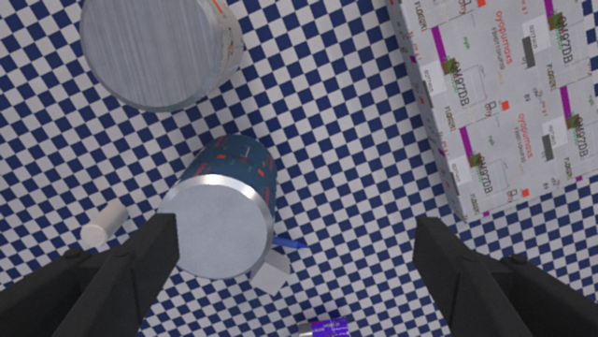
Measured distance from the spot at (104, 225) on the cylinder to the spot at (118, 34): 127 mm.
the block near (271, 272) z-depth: 243 mm
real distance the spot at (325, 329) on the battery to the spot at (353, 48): 196 mm
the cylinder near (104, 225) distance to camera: 218 mm
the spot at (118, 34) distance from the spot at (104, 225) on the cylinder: 127 mm
